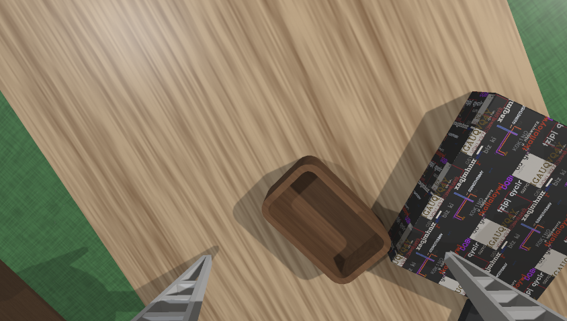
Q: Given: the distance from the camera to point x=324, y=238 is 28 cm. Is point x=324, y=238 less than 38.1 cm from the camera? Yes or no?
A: yes
